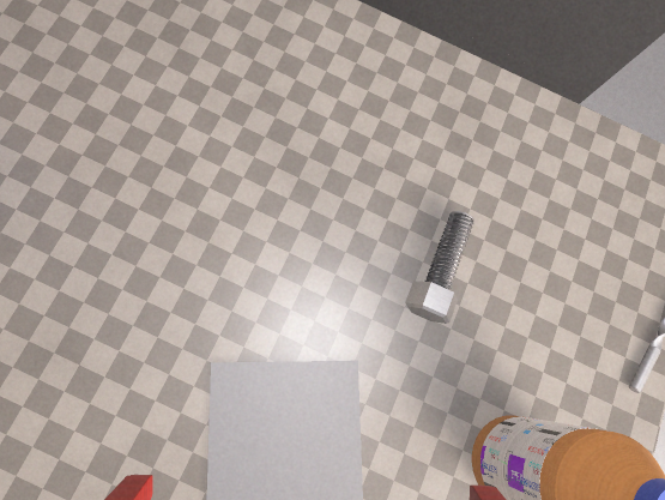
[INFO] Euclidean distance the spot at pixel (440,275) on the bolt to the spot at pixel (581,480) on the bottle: 16 centimeters
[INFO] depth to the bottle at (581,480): 26 centimeters
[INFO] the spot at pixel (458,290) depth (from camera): 40 centimeters
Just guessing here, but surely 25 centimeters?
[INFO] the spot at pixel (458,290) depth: 40 centimeters
